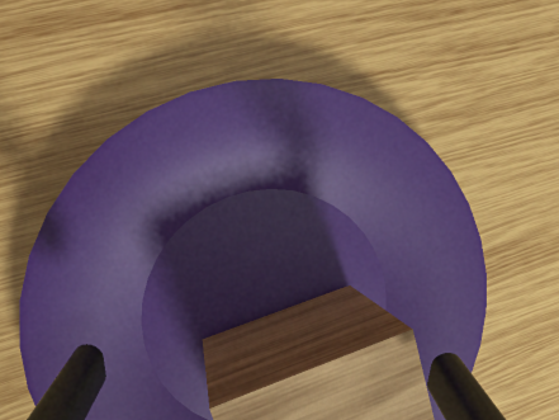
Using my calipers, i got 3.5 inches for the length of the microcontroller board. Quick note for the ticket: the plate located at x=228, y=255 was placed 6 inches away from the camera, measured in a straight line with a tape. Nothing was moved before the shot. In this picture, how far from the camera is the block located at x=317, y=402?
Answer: roughly 4.5 inches
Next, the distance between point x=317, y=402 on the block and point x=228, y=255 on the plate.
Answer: roughly 2.5 inches
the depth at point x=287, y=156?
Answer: roughly 5.9 inches
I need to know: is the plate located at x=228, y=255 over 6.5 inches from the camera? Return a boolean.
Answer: false
